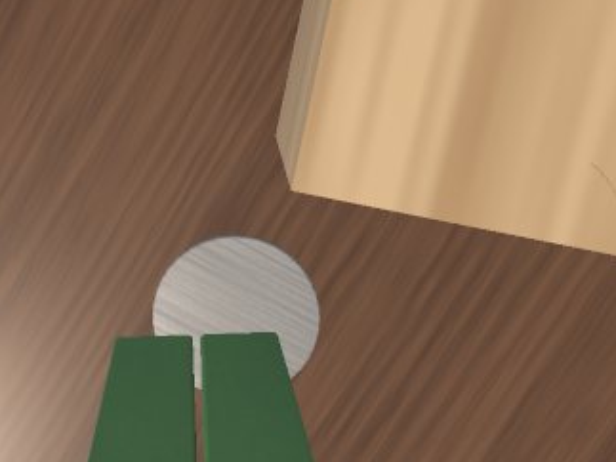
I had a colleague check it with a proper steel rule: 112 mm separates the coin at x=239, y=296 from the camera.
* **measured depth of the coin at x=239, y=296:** 112 mm.
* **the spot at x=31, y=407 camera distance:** 116 mm.
